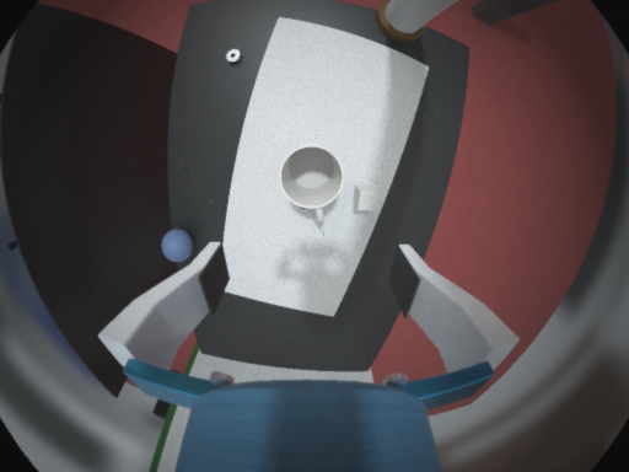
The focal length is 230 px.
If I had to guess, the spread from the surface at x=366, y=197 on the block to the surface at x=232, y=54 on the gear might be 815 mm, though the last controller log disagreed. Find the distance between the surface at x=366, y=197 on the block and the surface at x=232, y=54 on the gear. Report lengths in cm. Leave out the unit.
33.5
